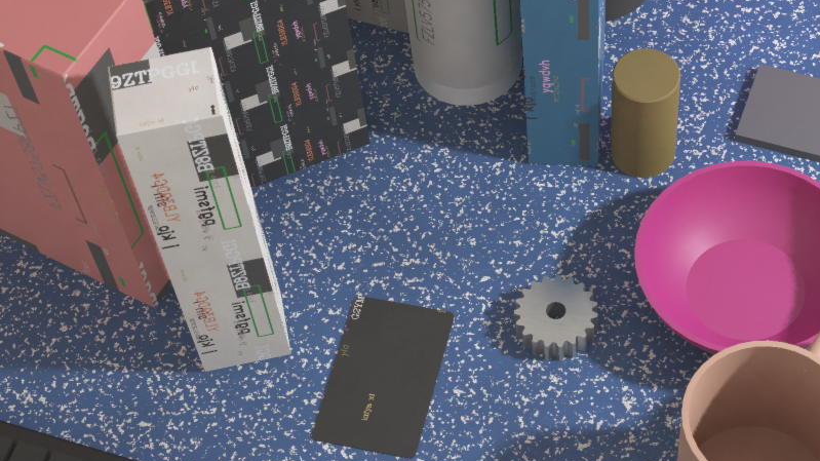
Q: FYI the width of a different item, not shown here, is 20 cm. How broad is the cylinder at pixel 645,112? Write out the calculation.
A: Distance from the camera ≈ 95.6 cm
Opposite edges: (612, 112), (678, 113)
Span in the image = √((678 − 612)² + (113 − 112)²) = 66 px
Focal length ≈ 1840 px
Real span = distance from the camera × span in the image ÷ focal length = 95.6 × 66 ÷ 1840 = 3.4 cm
